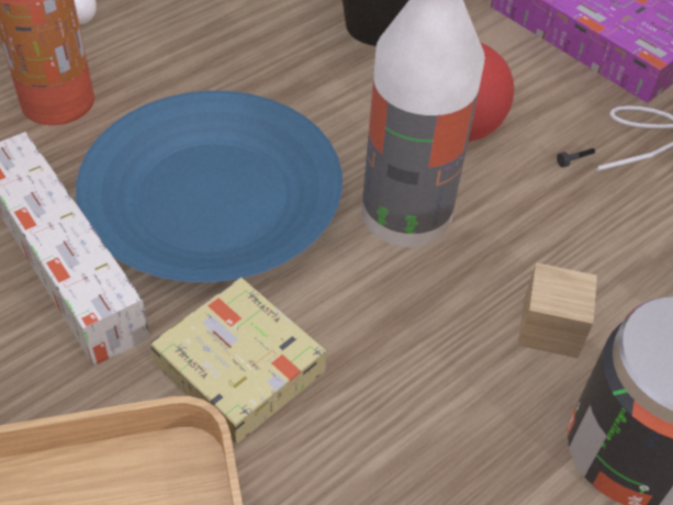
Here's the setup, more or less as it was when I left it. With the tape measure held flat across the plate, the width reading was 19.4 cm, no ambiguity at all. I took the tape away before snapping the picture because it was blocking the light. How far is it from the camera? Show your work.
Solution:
Real size = 19.4 cm (your figure)
Edges: (76, 186), (341, 186)
Apparent size = 341 − 76 = 265 px
Focal length ≈ 920 px
Depth = focal length × real size ÷ apparent size = 920 × 19.4 ÷ 265 = 67.4 cm
